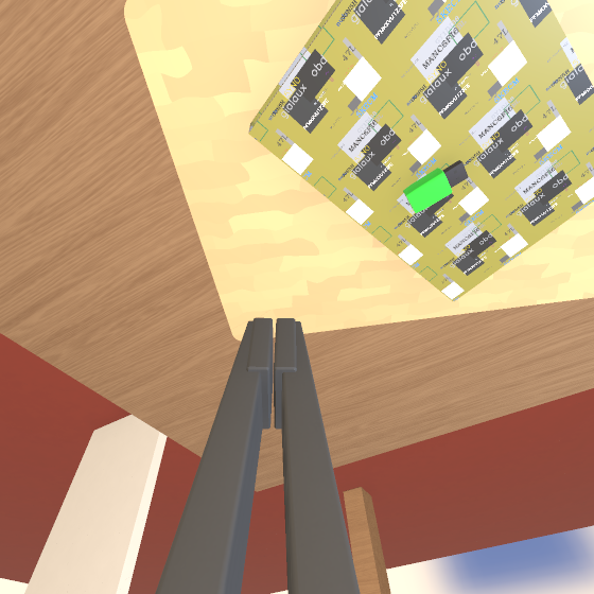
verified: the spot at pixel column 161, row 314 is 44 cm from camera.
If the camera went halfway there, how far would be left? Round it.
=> 22 cm
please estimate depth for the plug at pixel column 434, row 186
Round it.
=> approximately 30 cm
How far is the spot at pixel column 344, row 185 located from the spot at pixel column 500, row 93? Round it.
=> approximately 13 cm
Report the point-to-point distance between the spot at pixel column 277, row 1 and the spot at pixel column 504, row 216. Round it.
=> approximately 27 cm
